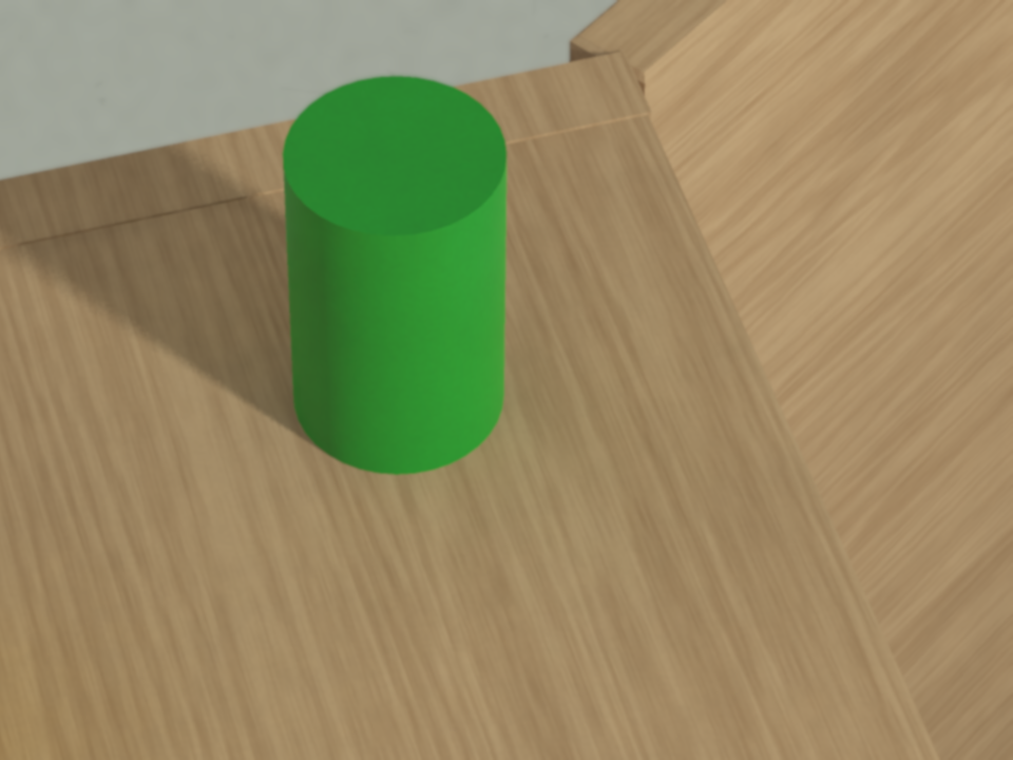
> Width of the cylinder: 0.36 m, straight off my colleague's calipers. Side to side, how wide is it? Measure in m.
I think there's been a mix-up: it looks like 0.028 m, not 0.36 m.
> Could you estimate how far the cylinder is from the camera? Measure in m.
0.532 m.
